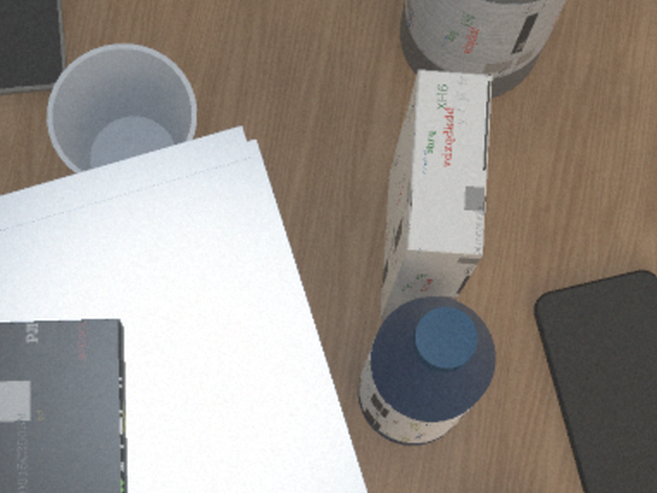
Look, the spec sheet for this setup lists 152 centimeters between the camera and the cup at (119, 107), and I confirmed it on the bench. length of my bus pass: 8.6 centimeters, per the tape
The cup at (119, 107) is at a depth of 152 centimeters.
